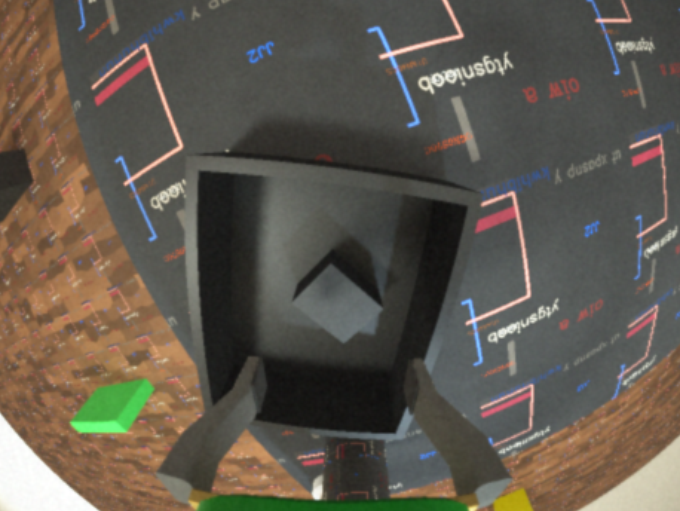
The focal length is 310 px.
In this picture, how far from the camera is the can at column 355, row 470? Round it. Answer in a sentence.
The z-distance from the camera to the can at column 355, row 470 is 9 inches.
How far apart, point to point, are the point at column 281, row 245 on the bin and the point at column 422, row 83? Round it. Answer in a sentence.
The vector from the point at column 281, row 245 on the bin to the point at column 422, row 83 has a length of 6 inches.
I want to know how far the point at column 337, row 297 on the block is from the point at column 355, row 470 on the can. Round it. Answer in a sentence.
Taking depth into account, the point at column 337, row 297 on the block and the point at column 355, row 470 on the can are 7 inches apart.
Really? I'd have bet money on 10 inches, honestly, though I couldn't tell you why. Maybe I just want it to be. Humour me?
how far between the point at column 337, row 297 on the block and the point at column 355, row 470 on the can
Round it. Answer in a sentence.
A straight line from the point at column 337, row 297 on the block to the point at column 355, row 470 on the can would be 7 inches long.
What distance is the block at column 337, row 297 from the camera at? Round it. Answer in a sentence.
The distance between the lens and the block at column 337, row 297 is 8 inches.
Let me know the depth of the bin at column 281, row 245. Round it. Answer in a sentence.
The distance from the camera to the bin at column 281, row 245 is 9 inches.
